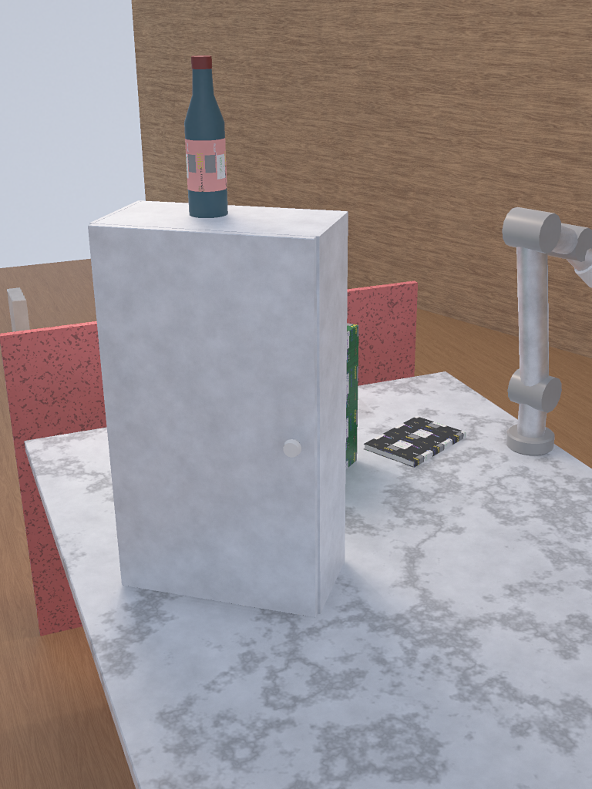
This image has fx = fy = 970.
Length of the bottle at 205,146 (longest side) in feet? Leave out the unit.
0.8
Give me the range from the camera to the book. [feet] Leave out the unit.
7.2
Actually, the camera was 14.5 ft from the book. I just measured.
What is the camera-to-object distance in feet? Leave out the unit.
14.5
